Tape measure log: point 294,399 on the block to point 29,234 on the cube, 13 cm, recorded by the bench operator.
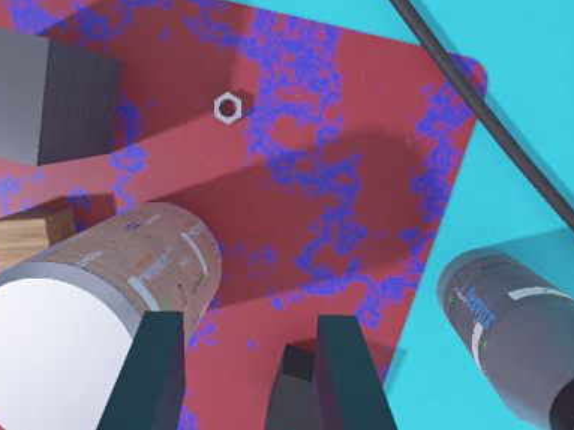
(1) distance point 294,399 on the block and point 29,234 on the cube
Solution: I get 13 cm.
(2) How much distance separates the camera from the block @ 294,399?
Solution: It's 20.8 cm away.
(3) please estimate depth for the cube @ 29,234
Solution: It's 20.4 cm away.
